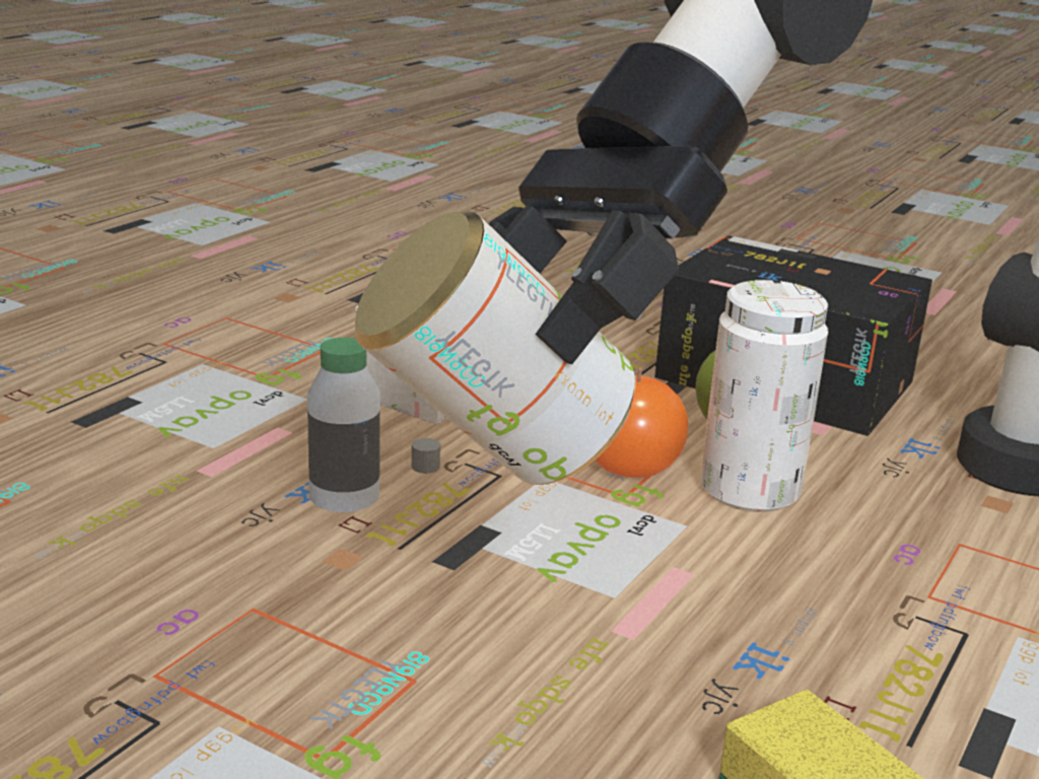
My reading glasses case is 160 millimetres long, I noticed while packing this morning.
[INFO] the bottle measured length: 117 millimetres.
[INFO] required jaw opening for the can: 71 millimetres.
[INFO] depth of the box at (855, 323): 975 millimetres.
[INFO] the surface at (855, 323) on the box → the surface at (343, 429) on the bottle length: 405 millimetres.
